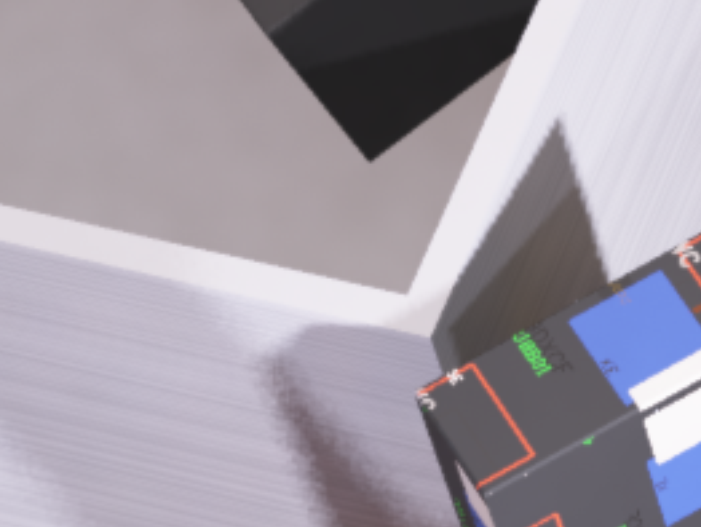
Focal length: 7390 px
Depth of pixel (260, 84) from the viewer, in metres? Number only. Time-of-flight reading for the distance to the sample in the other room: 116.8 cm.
2.06
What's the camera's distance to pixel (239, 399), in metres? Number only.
1.86
